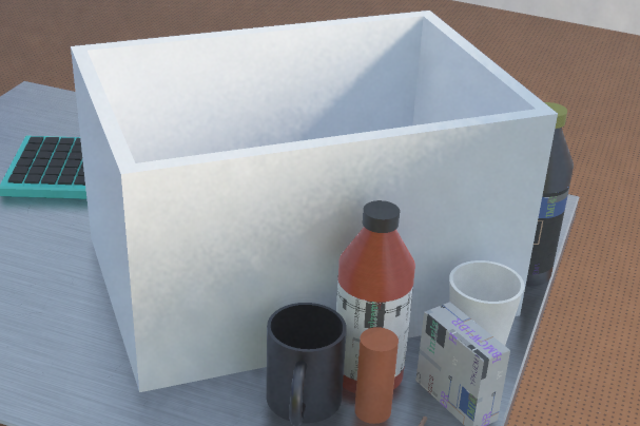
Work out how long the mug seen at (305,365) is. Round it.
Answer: 10 centimeters
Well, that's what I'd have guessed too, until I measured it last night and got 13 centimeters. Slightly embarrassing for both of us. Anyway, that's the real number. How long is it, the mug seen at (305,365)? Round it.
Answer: 13 centimeters
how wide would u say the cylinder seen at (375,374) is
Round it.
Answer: 4 centimeters
